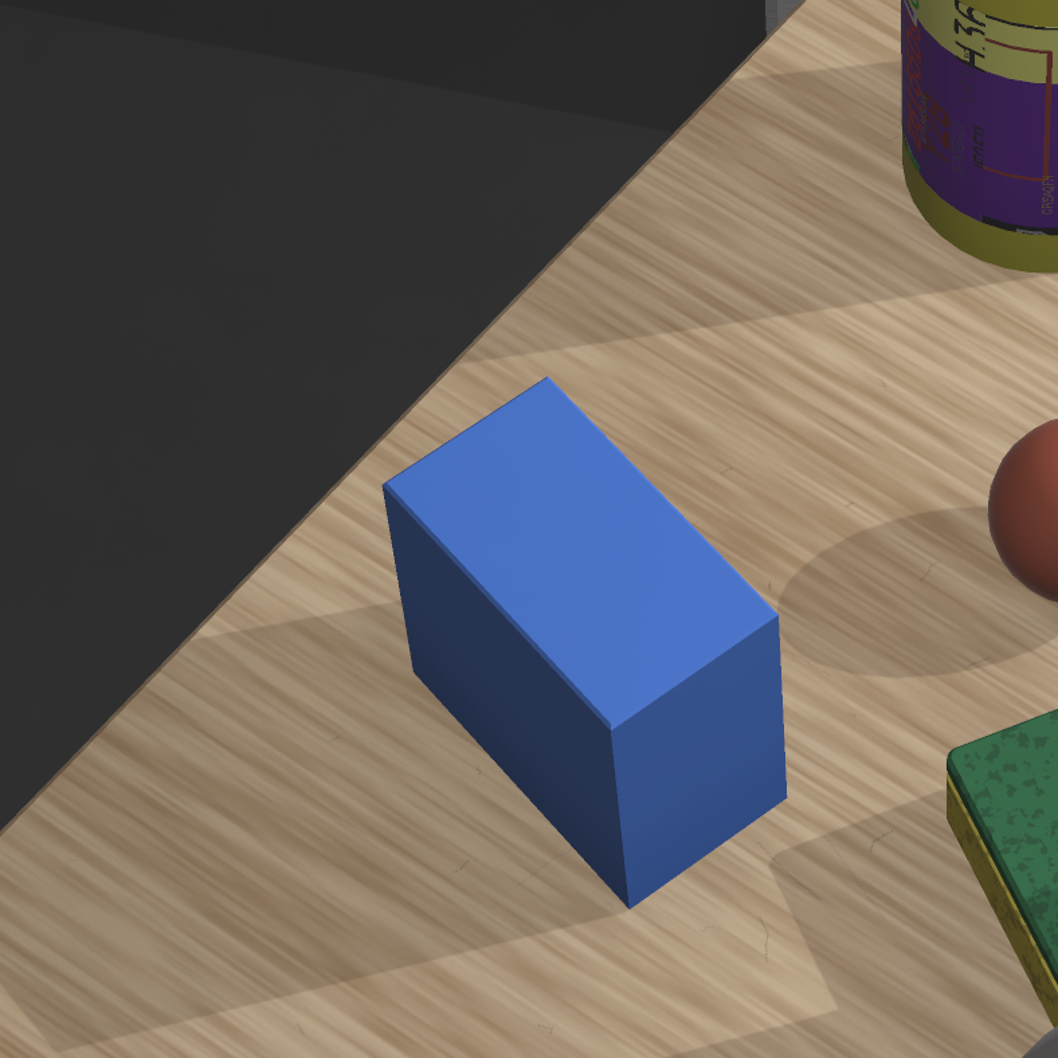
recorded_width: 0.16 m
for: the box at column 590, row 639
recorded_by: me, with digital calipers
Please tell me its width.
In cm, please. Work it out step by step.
Actual size = 16.0 cm (your figure)
So the width is 16.0 cm.
